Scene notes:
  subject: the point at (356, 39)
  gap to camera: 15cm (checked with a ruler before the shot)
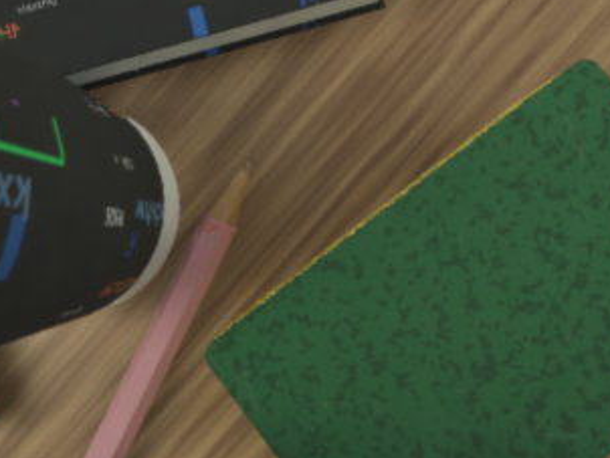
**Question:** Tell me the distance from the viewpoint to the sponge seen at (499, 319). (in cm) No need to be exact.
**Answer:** ~12cm

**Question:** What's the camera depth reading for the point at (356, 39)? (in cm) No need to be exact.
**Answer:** 15cm

